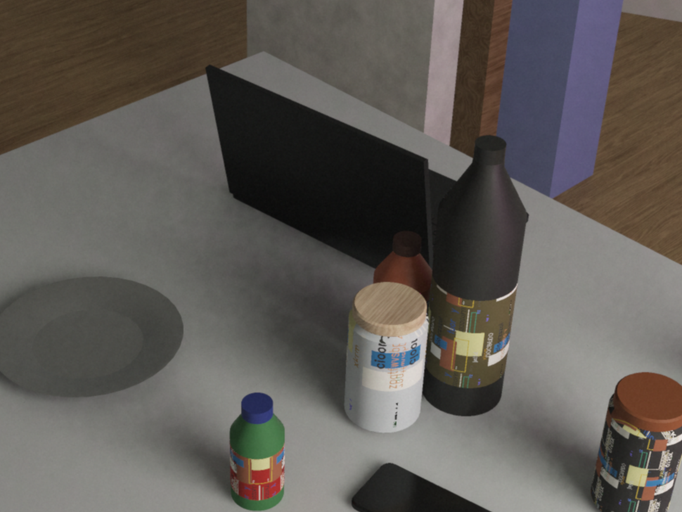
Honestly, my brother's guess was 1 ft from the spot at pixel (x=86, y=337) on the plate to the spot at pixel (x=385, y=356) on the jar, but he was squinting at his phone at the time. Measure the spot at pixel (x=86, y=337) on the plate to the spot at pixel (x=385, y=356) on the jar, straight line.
1.2 ft.
